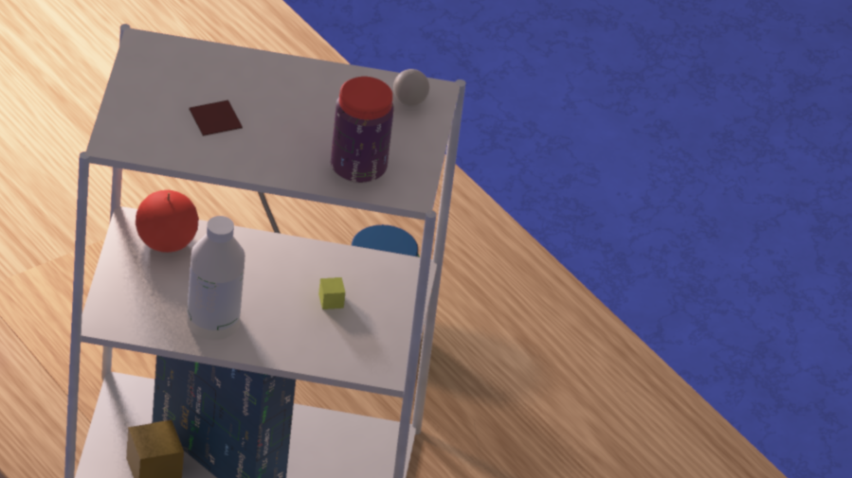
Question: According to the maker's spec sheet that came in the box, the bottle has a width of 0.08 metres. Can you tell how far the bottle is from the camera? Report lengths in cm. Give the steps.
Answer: Real size ≈ 8.0 cm (as stated)
Edges: (189, 275), (243, 279)
Apparent size = √((243 − 189)² + (279 − 275)²) = 54 px
Focal length ≈ 4240 px
Depth = focal length × real size / apparent size = 4240 × 8.0 / 54 = 628.1 cm
